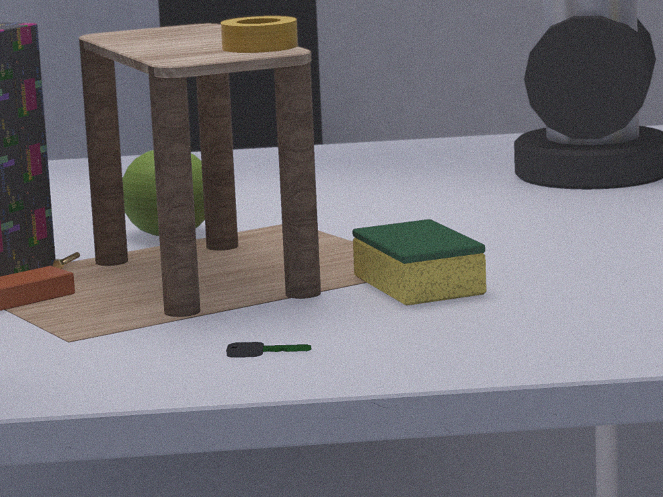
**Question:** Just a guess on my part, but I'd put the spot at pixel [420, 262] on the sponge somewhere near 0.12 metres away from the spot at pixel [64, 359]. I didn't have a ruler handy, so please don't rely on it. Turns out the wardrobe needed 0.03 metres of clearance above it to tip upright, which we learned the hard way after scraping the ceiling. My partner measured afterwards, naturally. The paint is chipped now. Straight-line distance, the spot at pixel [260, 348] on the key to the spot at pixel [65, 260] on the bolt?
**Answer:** around 0.31 metres

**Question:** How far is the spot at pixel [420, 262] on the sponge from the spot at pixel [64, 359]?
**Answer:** around 0.26 metres

